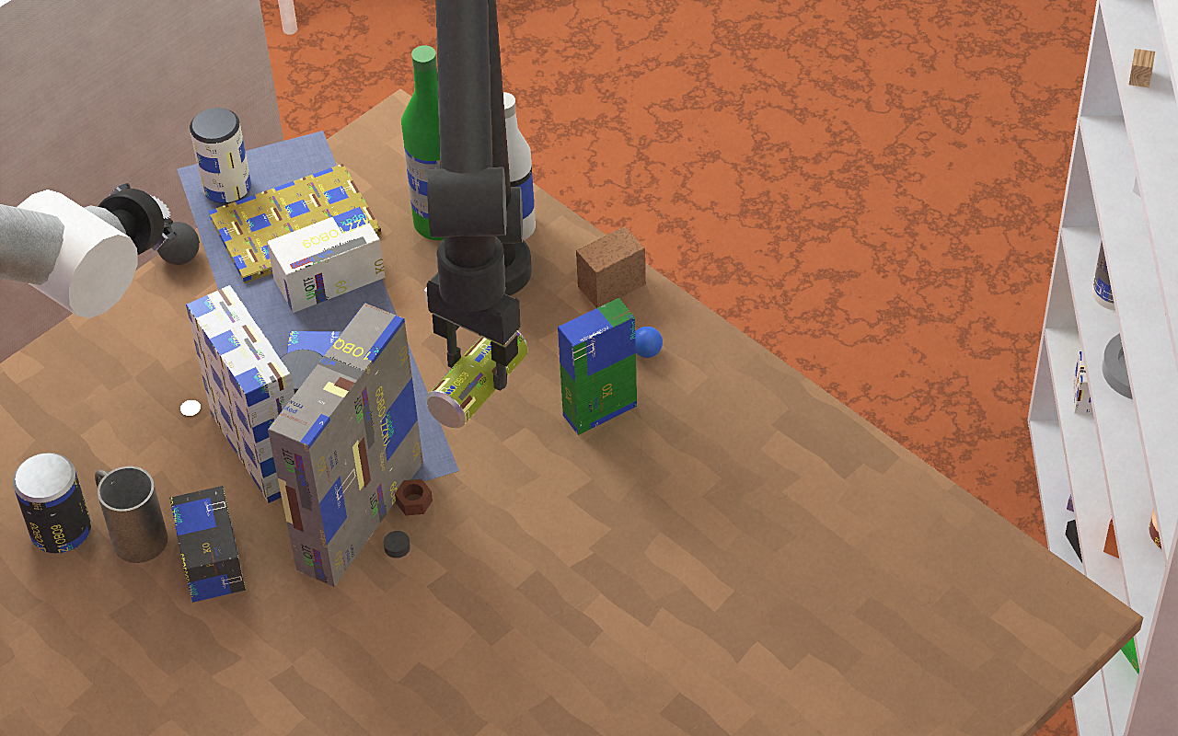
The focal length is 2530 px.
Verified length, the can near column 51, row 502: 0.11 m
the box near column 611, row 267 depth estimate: 2.83 m
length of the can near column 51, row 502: 0.11 m
